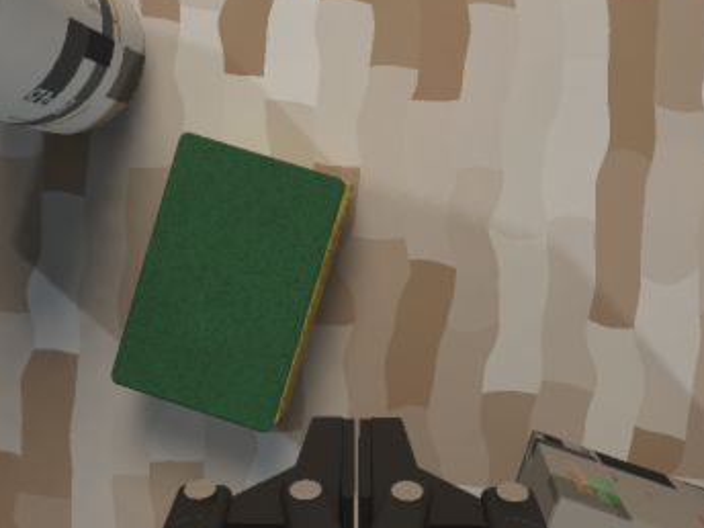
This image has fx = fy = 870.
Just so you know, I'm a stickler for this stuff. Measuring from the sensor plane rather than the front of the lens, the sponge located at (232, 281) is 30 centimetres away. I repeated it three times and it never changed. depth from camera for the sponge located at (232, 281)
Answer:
30 centimetres
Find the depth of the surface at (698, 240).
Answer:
~31.5 centimetres
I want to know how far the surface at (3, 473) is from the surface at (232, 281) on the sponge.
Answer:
~13.4 centimetres
